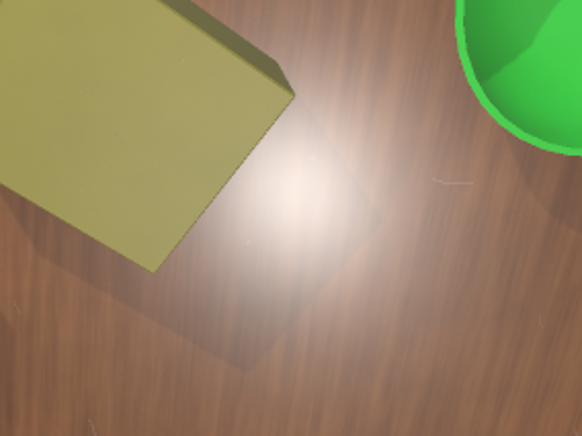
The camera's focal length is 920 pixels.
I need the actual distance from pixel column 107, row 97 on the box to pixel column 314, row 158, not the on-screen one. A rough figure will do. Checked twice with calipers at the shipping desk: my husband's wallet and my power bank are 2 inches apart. 4 inches
